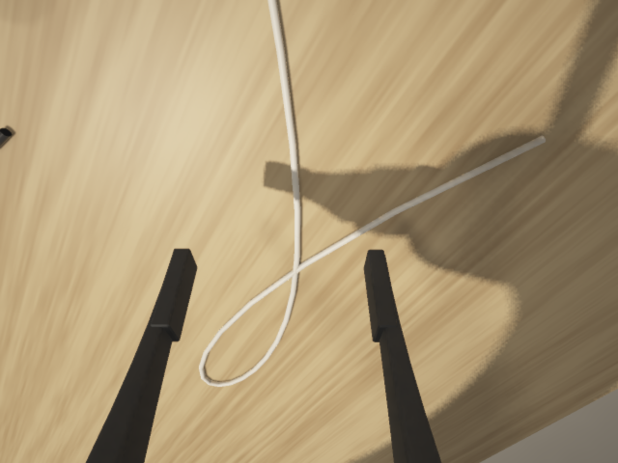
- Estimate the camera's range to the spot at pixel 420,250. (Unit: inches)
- Approx. 8.1 inches.
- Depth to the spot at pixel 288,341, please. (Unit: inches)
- Approx. 9.9 inches.
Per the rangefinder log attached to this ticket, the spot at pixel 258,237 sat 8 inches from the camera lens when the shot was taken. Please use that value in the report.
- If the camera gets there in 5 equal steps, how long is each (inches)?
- 1.6 inches.
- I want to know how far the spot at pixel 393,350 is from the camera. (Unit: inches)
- Approx. 4.3 inches.
